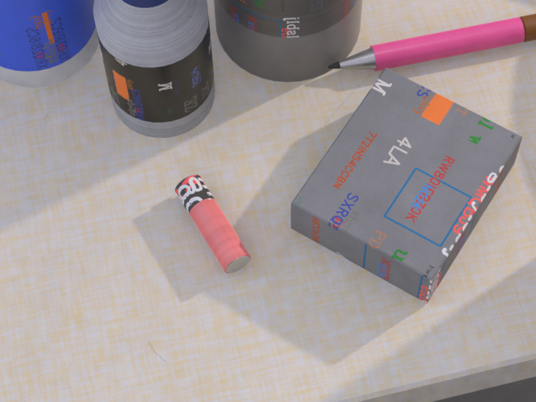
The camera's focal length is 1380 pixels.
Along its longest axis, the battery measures 5.2 cm.
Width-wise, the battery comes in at 1.4 cm.
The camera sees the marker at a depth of 69.7 cm.
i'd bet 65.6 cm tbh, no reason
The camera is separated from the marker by 69.7 cm.
